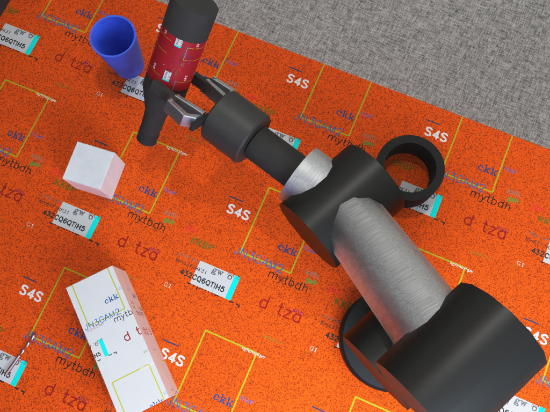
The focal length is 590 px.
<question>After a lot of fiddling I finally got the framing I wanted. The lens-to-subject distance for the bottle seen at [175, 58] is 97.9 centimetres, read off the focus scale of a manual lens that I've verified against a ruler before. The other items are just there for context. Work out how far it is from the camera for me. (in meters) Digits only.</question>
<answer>0.979</answer>
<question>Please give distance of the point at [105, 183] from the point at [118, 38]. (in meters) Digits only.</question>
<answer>0.314</answer>
